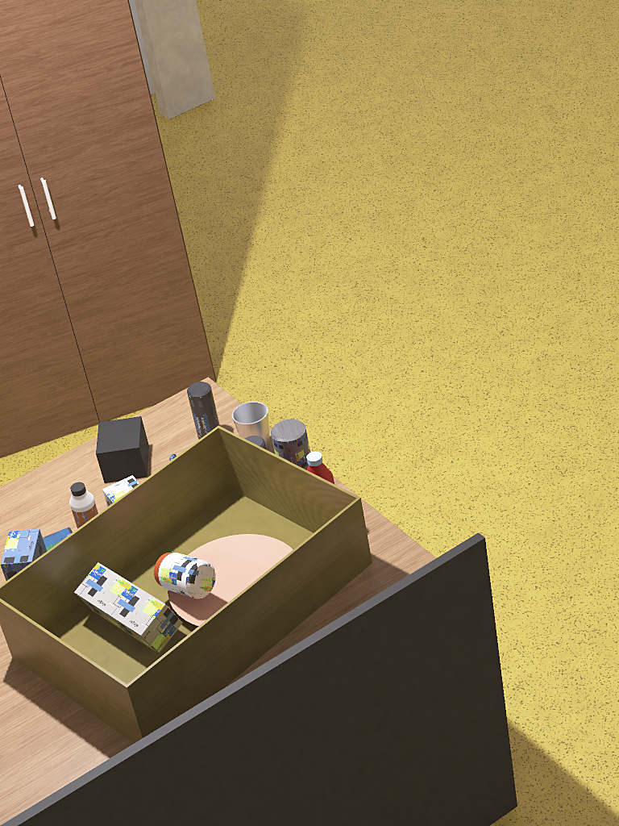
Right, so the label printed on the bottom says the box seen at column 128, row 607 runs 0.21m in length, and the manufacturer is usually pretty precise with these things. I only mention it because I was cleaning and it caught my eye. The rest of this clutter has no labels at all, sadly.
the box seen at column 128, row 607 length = 0.21m
